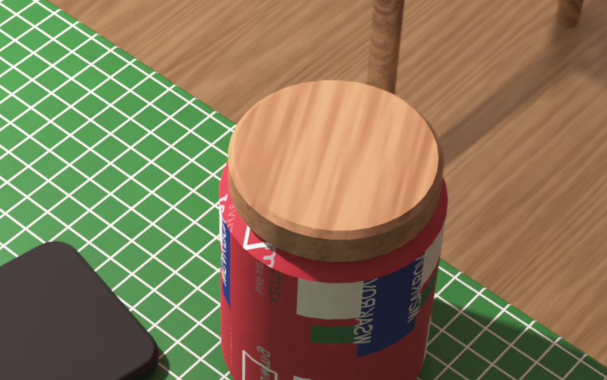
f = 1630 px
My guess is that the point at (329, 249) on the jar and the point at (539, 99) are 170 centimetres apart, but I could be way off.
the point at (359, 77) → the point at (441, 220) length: 128.8 centimetres
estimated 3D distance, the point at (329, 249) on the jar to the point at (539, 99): 132.3 centimetres
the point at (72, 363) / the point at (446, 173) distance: 116.3 centimetres
